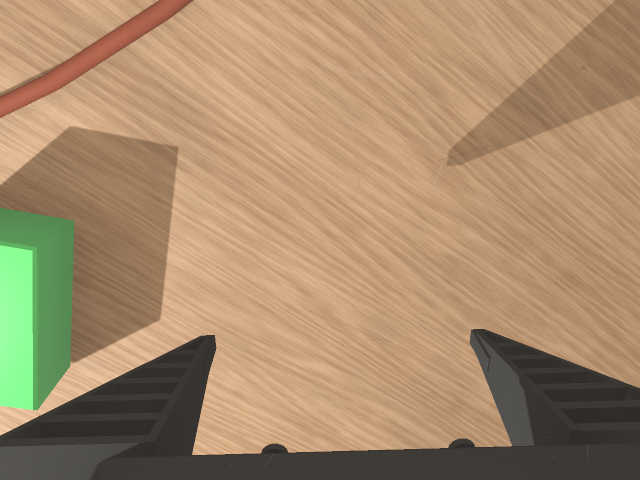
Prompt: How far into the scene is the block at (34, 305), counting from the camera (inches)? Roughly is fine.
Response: 6 inches

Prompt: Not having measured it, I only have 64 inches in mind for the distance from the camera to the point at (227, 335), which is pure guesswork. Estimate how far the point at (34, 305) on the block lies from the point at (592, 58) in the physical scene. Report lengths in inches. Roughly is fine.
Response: 8 inches

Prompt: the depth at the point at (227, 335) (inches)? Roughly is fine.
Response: 8 inches

